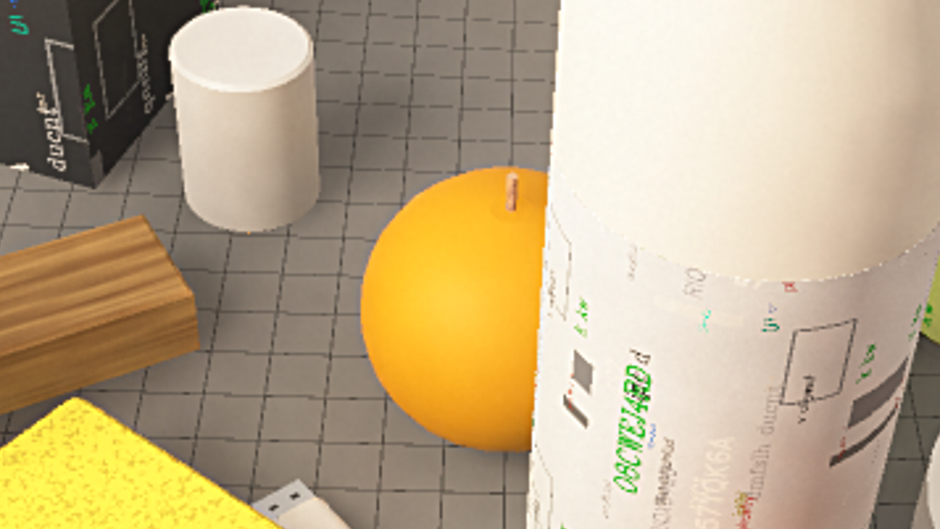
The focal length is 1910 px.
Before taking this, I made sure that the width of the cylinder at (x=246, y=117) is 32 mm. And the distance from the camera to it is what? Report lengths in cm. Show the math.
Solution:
Real size ≈ 3.2 cm (your figure)
Edges: (177, 122), (313, 116)
Size in the image = √((313 - 177)² + (122 - 116)²) = 136 px
Depth = focal length · real size / size in the image = 1910 · 3.2 / 136 = 44.9 cm
